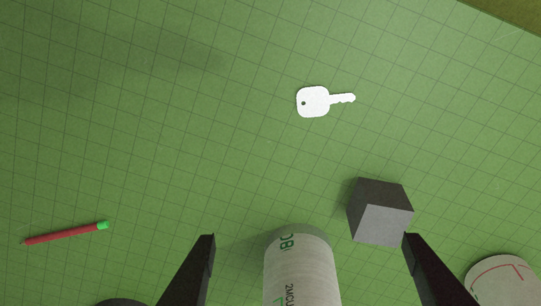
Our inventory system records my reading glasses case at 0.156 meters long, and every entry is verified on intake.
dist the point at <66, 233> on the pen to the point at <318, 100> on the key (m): 0.28
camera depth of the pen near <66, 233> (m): 0.397
